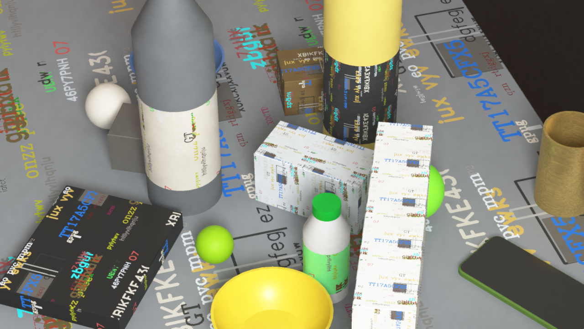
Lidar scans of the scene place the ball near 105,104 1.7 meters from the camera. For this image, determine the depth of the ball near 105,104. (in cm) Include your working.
Depth = 170.0 cm, as given
Answer: 170.0 cm
